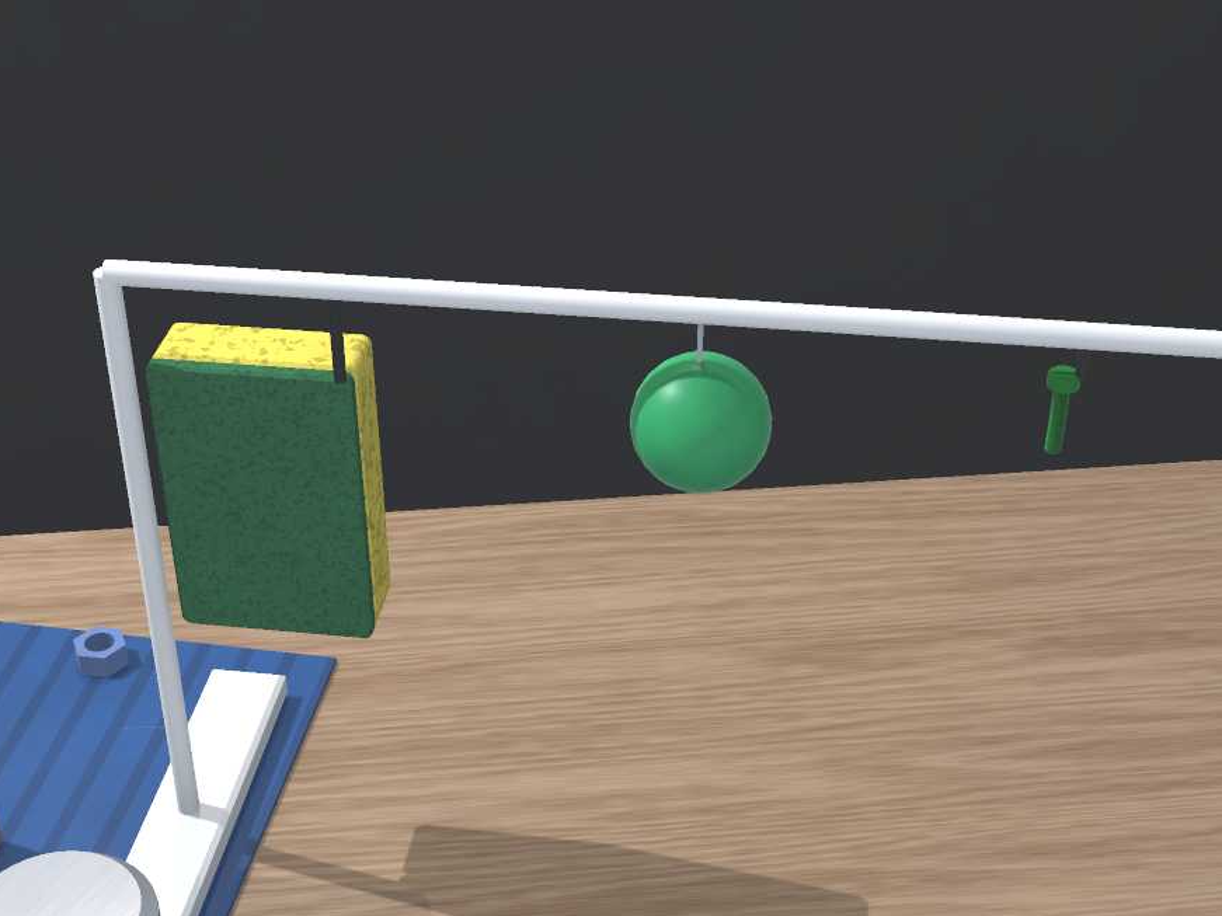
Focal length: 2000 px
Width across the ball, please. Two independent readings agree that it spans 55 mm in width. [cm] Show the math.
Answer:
True span ~ 5.5 cm (your figure)
Answer: 5.5 cm
